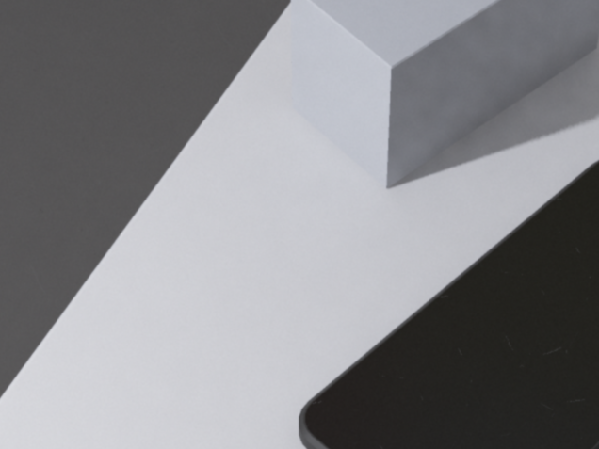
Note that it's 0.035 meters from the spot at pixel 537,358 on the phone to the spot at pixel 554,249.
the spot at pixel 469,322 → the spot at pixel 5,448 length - 0.118 meters.
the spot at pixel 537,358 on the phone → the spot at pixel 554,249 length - 0.035 meters.
